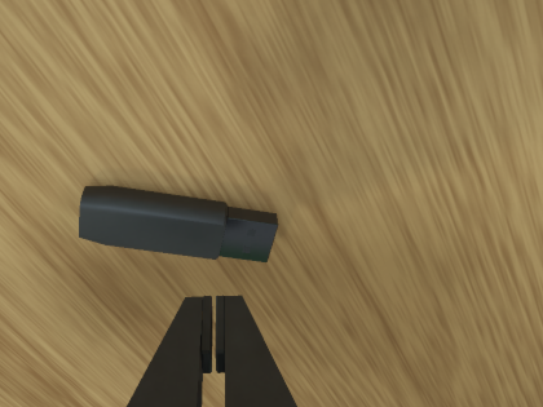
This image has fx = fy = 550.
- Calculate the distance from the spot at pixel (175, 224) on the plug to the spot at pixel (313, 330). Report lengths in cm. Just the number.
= 5.8
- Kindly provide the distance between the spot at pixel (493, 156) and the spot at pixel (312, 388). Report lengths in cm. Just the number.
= 9.1
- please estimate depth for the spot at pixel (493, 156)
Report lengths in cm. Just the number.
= 12.6
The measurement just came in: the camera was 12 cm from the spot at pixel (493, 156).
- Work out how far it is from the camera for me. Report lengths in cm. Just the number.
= 12
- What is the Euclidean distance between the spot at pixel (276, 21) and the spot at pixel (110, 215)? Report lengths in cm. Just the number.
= 5.2
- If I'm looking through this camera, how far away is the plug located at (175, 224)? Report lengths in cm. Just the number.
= 11.6
